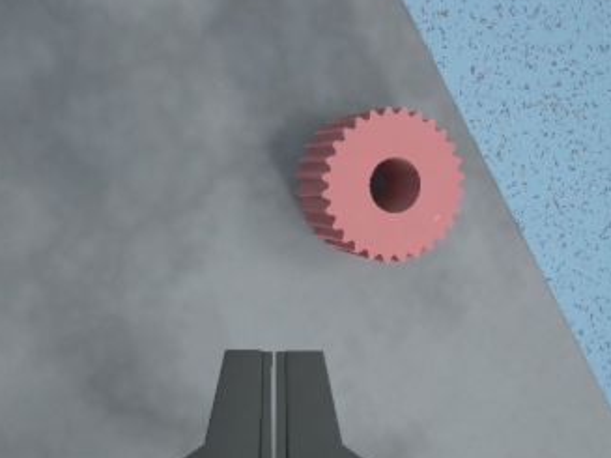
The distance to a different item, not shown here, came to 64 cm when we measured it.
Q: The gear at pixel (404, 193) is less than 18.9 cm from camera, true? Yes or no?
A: yes
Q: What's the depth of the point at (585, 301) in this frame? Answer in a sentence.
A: Measured from the camera, the point at (585, 301) is 125.1 cm away.
